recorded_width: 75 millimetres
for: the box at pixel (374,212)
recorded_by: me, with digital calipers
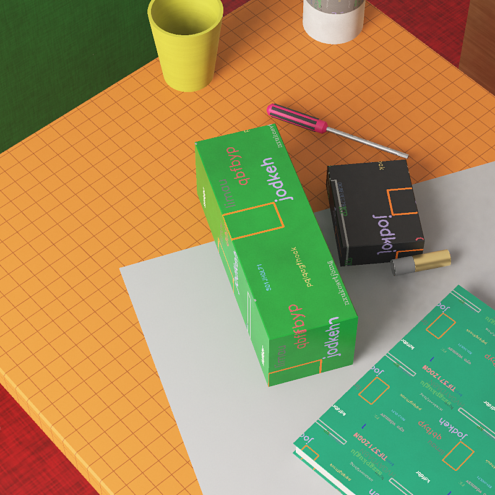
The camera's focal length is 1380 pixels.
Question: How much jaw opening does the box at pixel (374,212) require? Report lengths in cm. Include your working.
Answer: Physical span: about 7.5 cm (your figure)
Answer: 7.5 cm
